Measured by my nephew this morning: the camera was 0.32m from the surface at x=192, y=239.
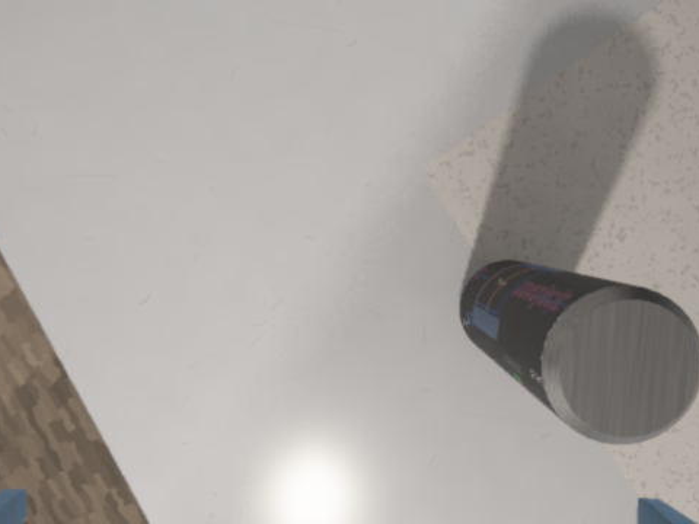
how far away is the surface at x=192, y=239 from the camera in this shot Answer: I'll go with the given 0.32m.
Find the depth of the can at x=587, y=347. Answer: It's 0.191m away.
